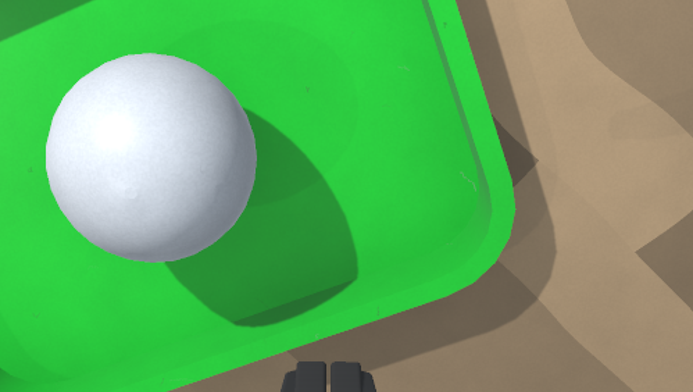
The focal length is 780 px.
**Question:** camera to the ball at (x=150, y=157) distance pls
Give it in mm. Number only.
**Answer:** 186

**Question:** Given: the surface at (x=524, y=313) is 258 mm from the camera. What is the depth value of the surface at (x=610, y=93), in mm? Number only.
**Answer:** 235

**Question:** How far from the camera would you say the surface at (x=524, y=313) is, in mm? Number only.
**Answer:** 258

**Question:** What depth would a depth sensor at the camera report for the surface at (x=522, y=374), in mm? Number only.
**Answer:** 266

